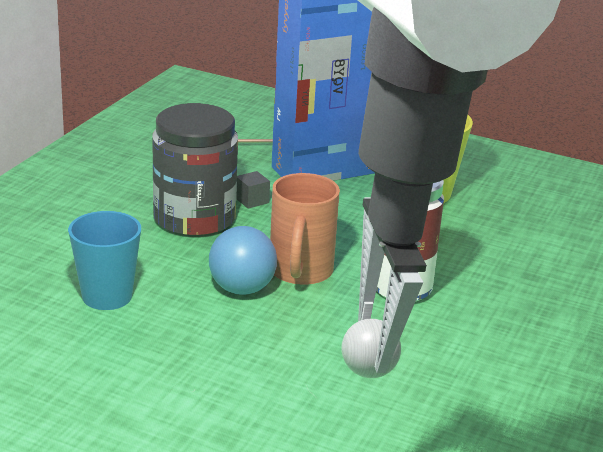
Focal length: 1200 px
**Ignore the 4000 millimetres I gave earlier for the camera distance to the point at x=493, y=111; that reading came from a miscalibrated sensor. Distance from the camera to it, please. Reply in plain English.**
It's 3863 millimetres away.

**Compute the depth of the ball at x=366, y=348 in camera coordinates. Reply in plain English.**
The ball at x=366, y=348 sits about 845 millimetres away.

